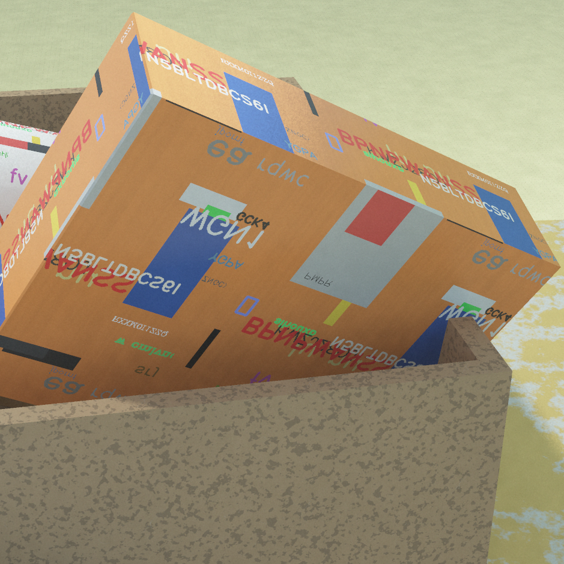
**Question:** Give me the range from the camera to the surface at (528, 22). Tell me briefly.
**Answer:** Looks like 3960 millimeters.

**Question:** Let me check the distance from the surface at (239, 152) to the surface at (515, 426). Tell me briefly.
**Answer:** Around 381 millimeters, point to point.

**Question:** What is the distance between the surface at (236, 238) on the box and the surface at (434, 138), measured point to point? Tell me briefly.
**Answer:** Around 2555 millimeters.

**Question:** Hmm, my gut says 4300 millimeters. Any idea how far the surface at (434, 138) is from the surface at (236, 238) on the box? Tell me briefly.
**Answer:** Around 2555 millimeters.

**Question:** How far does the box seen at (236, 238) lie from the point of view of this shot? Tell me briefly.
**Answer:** Somewhere near 480 millimeters.

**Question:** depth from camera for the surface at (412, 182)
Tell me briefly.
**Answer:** Looks like 504 millimeters.

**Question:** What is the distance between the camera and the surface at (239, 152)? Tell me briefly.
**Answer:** 451 millimeters.

